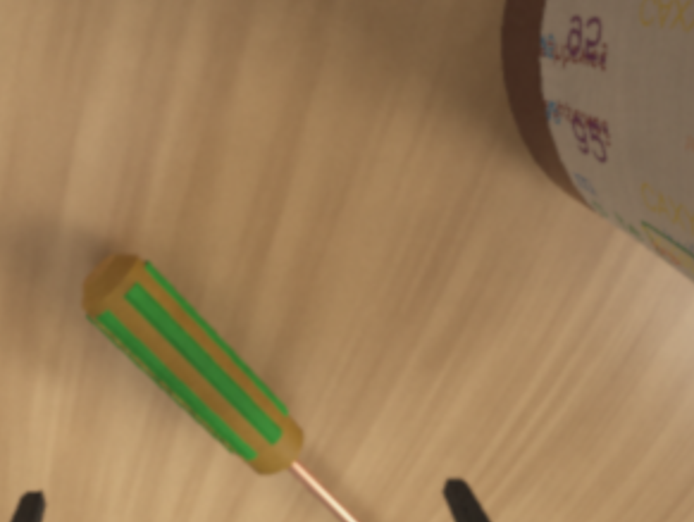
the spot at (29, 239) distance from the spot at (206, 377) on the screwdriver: 44 mm
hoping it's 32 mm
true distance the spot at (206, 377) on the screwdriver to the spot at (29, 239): 44 mm
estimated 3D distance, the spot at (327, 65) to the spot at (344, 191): 24 mm
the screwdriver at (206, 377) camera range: 104 mm
